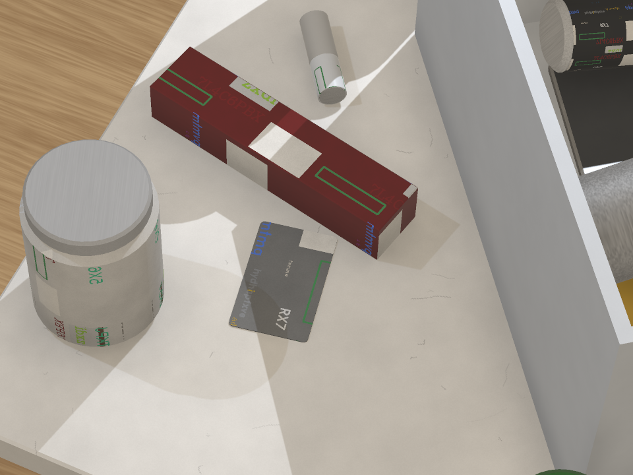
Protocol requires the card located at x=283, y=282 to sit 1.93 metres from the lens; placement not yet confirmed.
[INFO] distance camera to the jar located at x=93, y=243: 1.36 metres
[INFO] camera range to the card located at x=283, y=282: 1.49 metres
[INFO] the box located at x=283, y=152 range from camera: 1.51 metres
